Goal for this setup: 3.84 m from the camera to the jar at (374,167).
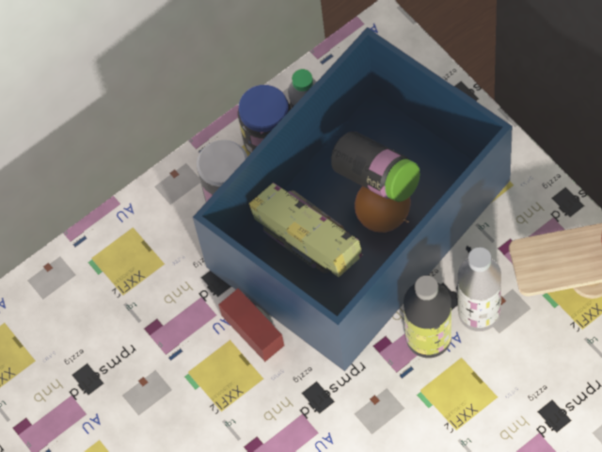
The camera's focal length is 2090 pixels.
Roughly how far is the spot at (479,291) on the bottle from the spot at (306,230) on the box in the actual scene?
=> 0.25 m.
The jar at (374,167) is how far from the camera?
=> 2.92 m.
